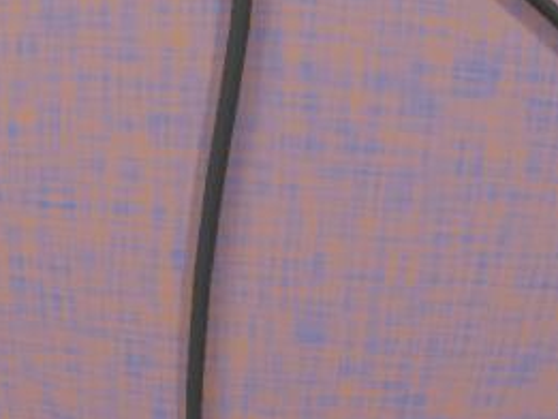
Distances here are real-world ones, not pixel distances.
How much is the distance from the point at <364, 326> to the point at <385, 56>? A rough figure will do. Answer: approx. 7 cm
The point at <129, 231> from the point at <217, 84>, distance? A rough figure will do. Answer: approx. 4 cm
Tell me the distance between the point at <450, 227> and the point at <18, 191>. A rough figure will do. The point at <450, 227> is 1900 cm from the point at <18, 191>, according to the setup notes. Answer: It looks closer to 11 cm, so I'd double-check that 1900 cm.
